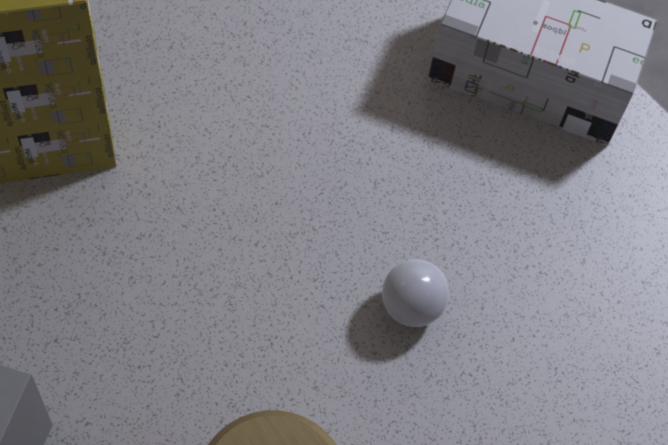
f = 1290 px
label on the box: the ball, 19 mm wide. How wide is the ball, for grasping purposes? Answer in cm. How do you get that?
Physical size = 1.9 cm (your figure)
No estimate is needed, so the answer is 1.9 cm.
